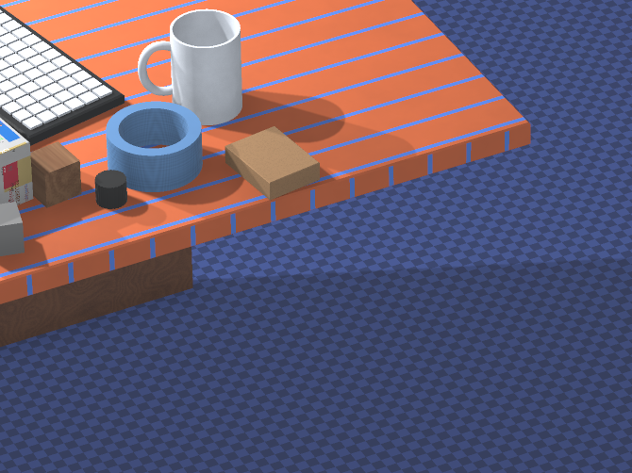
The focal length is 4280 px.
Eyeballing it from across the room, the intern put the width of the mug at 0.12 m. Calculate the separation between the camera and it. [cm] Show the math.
True size ~ 11.4 cm
Edge pixels: (138, 69), (240, 66)
Size in pixels = sqrt((240 - 138)**2 + (69 - 66)**2) = 102 px
Distance from the camera = focal length * true size / size in pixels = 4280 * 11.4 / 102 = 478.4 cm
